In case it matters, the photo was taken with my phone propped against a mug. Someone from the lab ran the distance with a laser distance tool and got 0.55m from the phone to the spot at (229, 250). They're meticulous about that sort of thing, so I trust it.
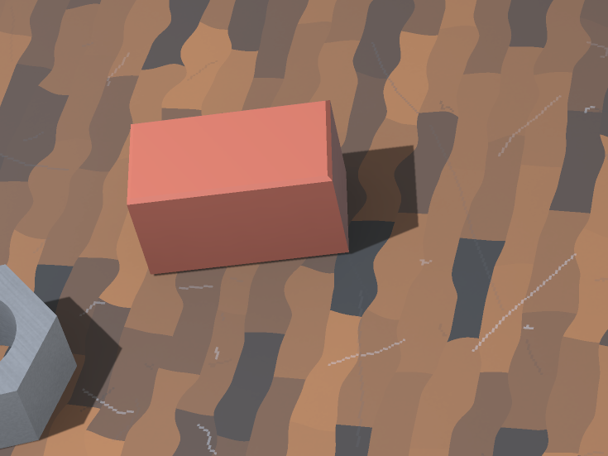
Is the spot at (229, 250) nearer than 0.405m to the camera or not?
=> no
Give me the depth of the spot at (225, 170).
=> 0.537m
